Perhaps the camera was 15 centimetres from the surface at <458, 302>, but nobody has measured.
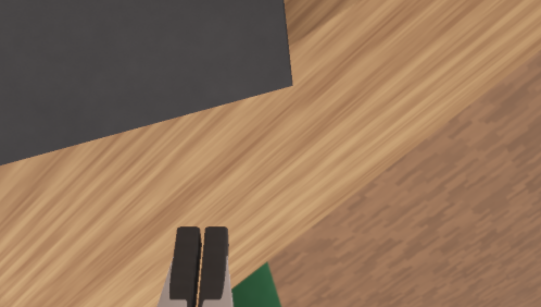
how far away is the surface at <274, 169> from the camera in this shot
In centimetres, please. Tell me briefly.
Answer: Somewhere near 27.7 centimetres.
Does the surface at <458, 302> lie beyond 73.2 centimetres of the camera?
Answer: yes
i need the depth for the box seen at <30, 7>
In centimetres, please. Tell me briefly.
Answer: 15.8 centimetres from the camera.
